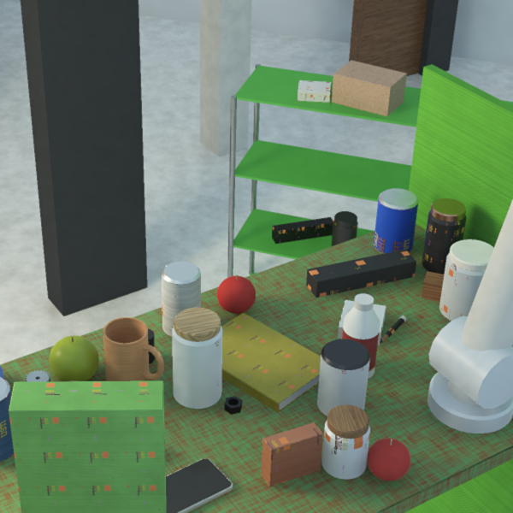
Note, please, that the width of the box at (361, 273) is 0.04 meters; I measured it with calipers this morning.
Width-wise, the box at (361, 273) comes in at 0.04 meters.
